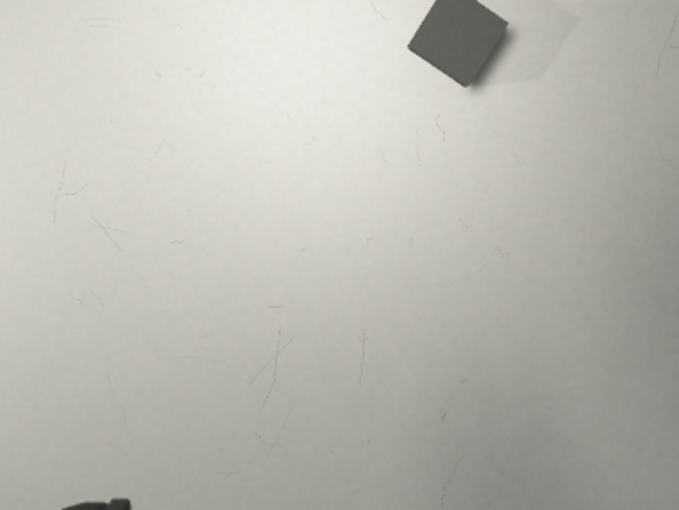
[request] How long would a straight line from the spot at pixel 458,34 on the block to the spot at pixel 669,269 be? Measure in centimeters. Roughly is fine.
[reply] 14 cm
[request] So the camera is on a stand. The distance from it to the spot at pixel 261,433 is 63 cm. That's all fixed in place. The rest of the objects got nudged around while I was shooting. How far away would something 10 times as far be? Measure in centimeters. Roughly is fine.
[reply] 630 cm
